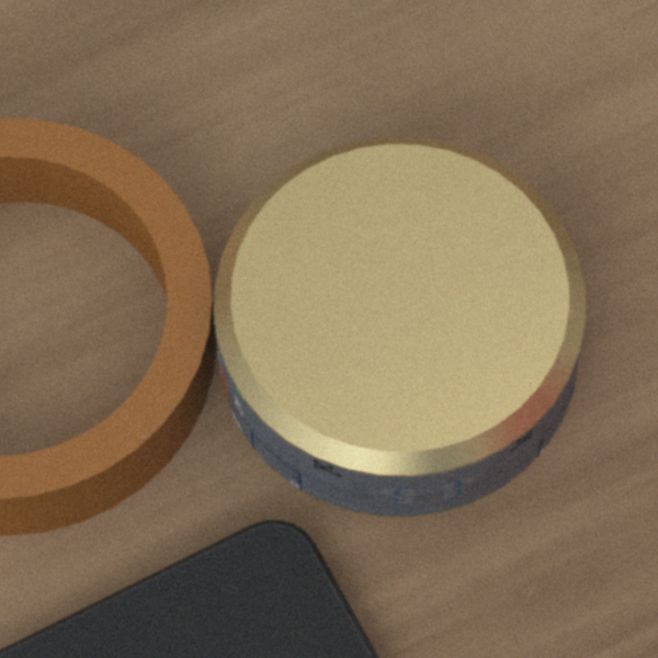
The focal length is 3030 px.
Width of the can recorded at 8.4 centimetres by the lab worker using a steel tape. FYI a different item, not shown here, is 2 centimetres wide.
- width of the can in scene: 8.4 centimetres
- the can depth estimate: 68.8 centimetres
